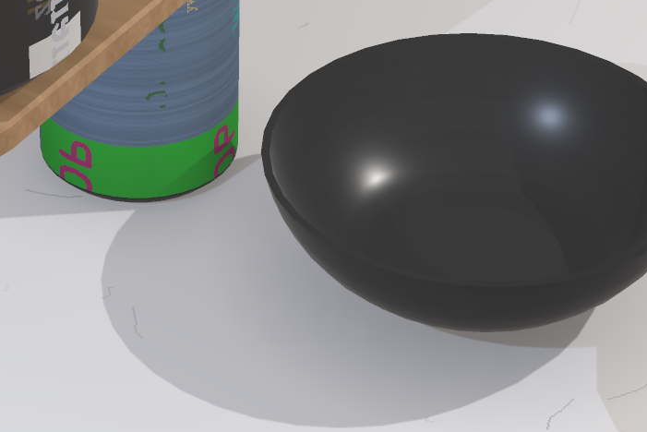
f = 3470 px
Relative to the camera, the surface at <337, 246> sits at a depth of 1173 mm.
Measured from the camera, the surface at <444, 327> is 1194 mm away.
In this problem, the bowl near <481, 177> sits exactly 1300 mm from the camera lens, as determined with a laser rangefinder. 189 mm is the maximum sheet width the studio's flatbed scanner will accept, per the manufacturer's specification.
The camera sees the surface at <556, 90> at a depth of 1299 mm.
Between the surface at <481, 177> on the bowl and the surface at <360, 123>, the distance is 50 mm.
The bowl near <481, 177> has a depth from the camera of 1300 mm.
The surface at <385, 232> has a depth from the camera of 1275 mm.
